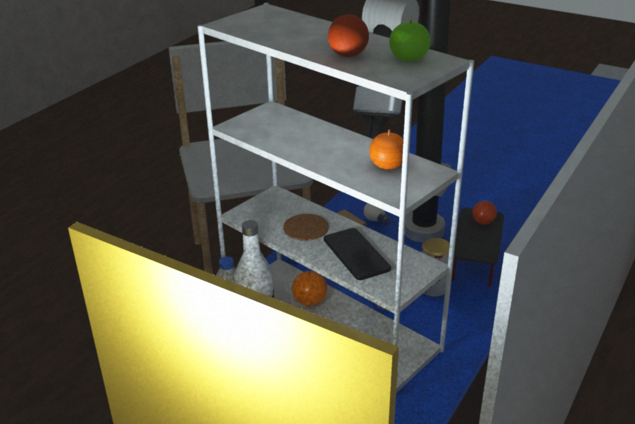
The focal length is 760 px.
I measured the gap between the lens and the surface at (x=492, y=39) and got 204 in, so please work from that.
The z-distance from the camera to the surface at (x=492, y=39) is 204 in.
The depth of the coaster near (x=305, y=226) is 61.1 in.
